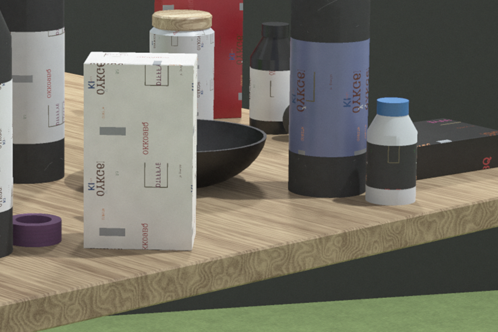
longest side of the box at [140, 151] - 0.17 metres.
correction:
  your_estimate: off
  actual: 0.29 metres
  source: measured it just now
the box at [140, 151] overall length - 0.29 metres.
